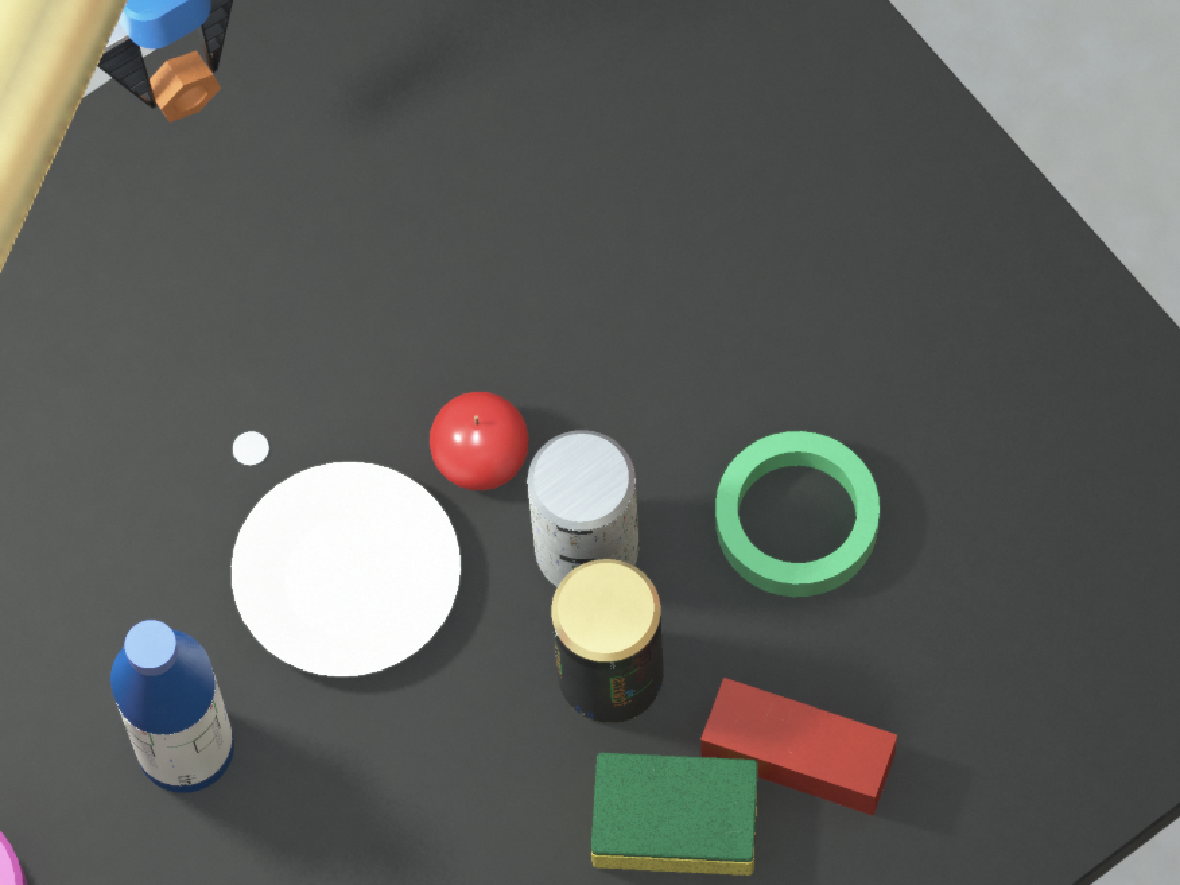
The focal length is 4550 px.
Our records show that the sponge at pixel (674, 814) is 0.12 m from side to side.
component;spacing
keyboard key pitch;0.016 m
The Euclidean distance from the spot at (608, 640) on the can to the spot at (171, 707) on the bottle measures 0.32 m.
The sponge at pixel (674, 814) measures 0.12 m across.
